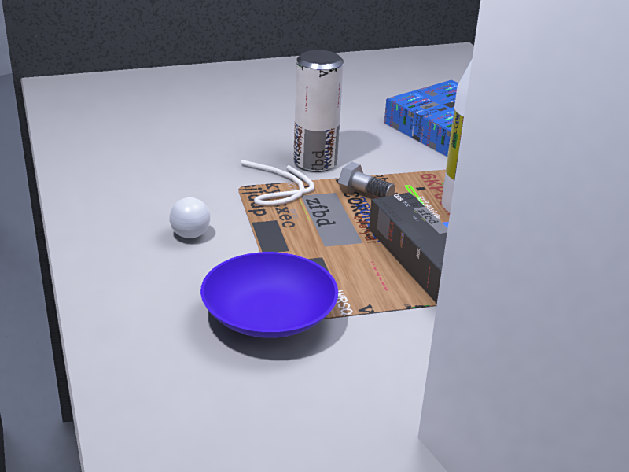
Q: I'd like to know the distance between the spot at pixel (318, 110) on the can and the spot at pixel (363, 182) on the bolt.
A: Roughly 9.8 centimeters in a straight line.
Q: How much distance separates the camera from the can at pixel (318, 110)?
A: Maybe 100.2 centimeters.
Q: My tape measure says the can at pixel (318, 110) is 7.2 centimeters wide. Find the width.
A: 7.2 centimeters wide.
